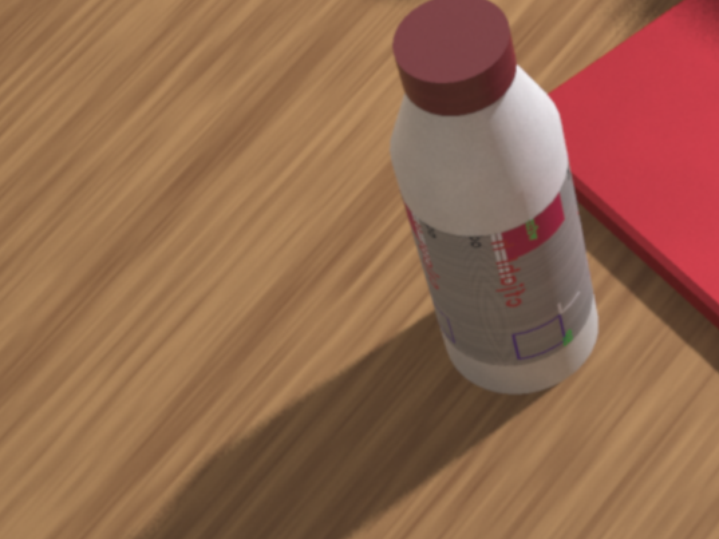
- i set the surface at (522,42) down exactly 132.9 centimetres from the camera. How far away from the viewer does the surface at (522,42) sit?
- I'll go with the given 132.9 centimetres.
